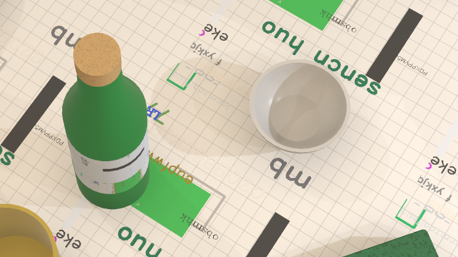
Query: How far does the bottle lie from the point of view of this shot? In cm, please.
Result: The depth is 78.7 cm.
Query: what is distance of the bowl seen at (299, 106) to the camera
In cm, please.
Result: Estimated at 95.9 cm.
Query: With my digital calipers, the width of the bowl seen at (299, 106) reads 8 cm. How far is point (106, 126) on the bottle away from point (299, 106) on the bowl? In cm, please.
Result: 23.3 cm
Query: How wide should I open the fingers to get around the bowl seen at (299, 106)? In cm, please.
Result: 8 cm
